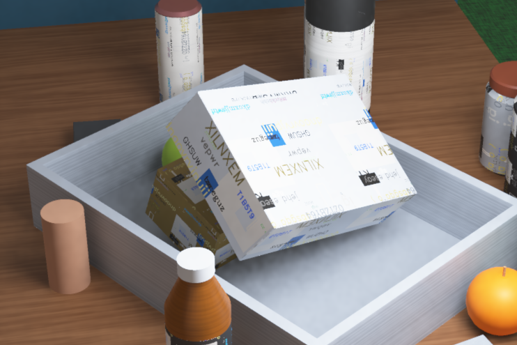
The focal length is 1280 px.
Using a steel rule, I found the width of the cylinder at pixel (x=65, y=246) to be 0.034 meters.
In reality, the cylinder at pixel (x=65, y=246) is 0.034 meters wide.
